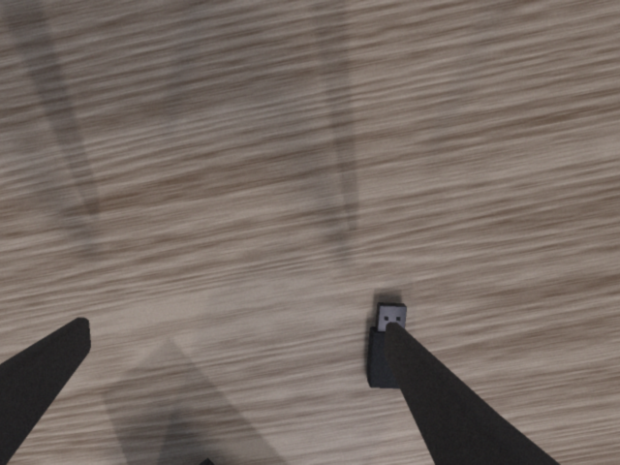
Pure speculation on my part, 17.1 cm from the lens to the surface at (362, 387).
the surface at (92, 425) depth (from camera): 18.1 cm
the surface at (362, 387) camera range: 18.8 cm
